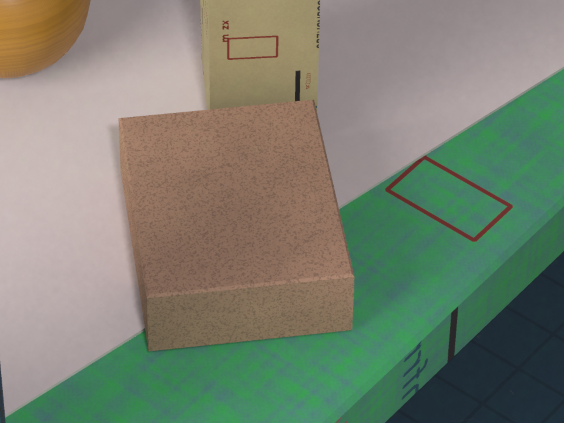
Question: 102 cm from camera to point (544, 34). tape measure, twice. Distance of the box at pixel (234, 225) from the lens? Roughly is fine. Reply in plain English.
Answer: The depth is 92 cm.

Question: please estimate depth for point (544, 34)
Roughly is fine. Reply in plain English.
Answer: No need to estimate: it's 102 cm.

